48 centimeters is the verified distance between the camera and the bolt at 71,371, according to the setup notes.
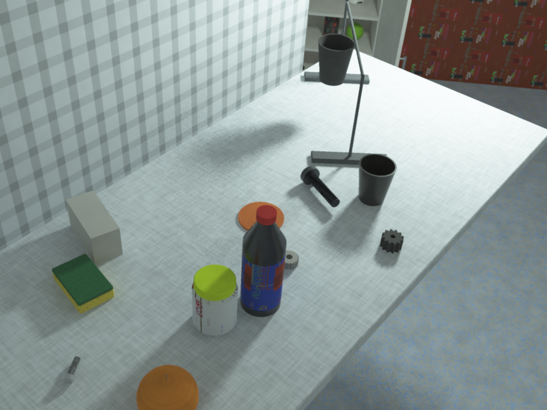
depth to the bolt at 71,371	48 centimeters
